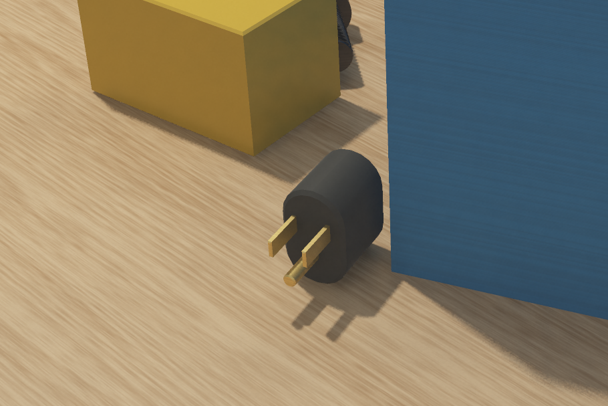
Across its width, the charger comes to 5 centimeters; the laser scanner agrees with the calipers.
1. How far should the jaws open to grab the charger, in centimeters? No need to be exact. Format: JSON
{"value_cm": 5}
